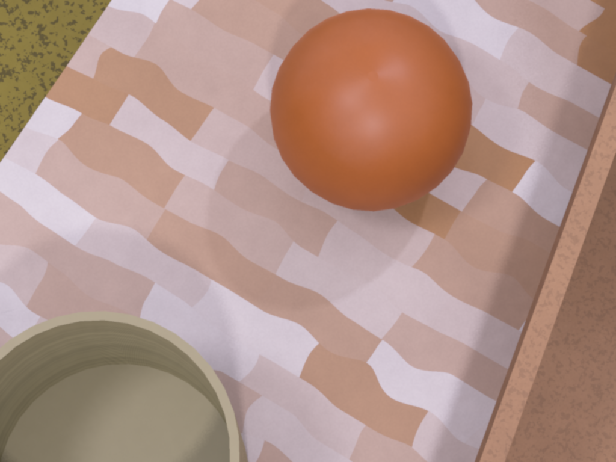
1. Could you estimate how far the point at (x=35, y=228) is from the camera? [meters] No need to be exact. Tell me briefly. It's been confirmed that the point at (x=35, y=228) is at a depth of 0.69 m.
The range from the camera to the point at (x=35, y=228) is 0.69 m.
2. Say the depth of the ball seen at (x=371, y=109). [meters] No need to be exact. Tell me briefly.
The z-distance from the camera to the ball seen at (x=371, y=109) is 0.63 m.
